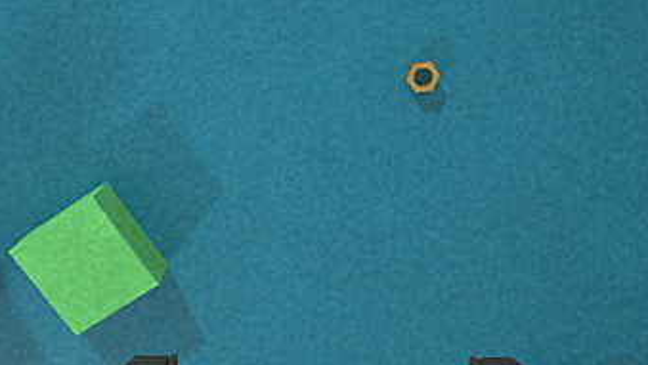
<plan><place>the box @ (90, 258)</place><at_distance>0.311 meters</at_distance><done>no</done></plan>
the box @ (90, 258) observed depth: 0.343 meters.
